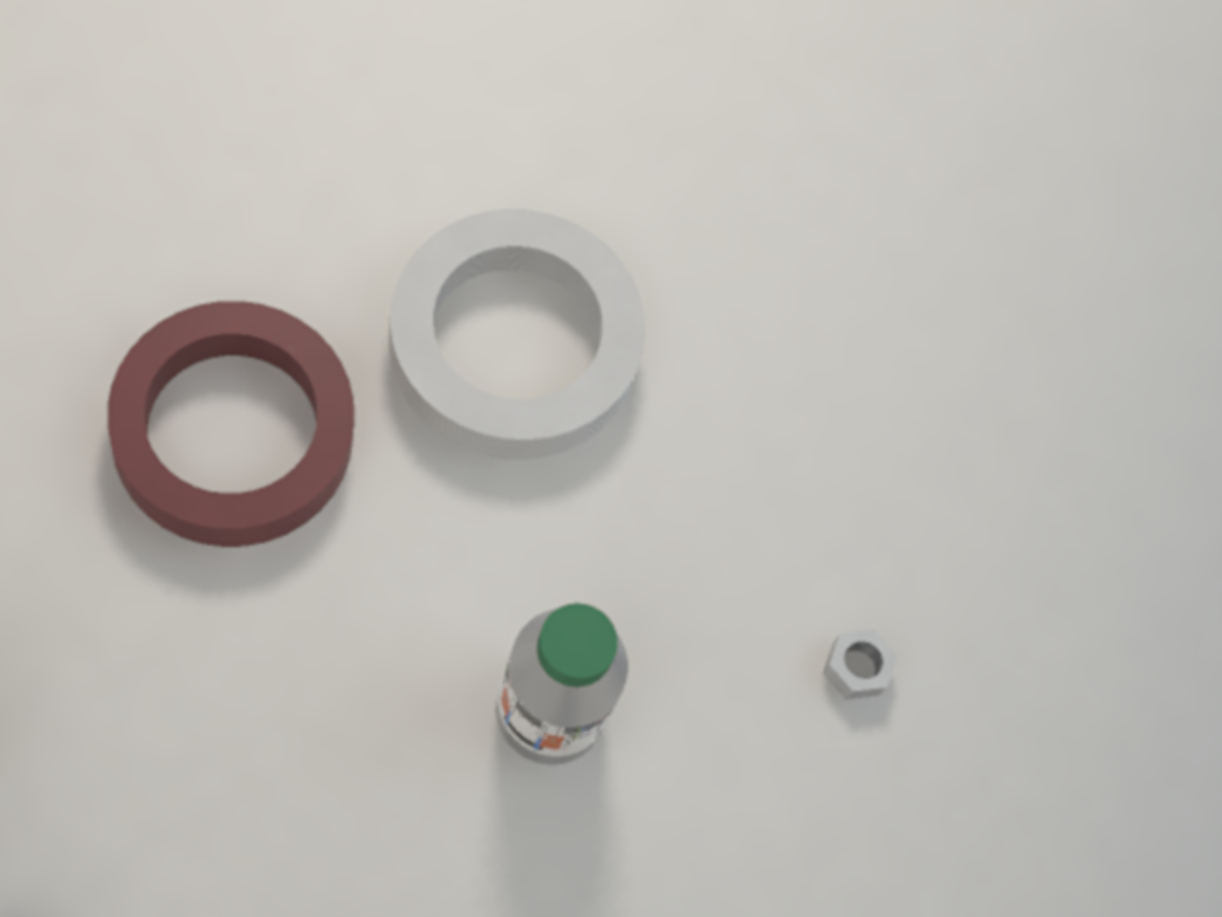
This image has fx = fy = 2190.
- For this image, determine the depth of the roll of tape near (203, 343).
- Approximately 97.8 centimeters
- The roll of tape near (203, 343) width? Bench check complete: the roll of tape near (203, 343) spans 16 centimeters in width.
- 16 centimeters
